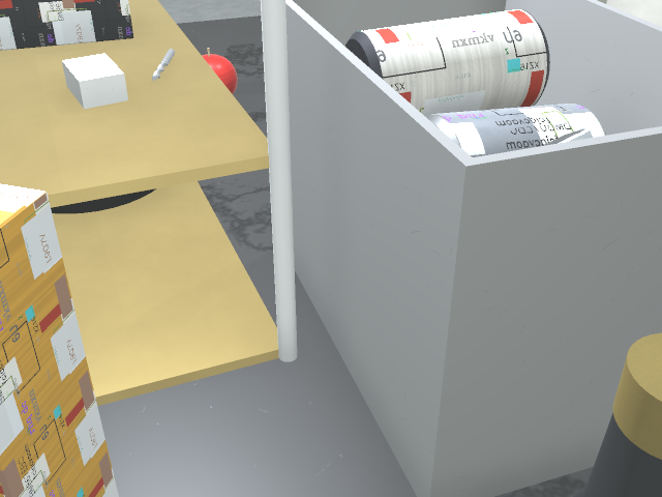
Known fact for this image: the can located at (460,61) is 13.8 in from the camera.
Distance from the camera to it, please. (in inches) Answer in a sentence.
The can located at (460,61) is at a depth of 13.8 in.
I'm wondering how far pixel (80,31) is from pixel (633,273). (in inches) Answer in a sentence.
The Euclidean distance from pixel (633,273) to pixel (80,31) measures 14.3 in.
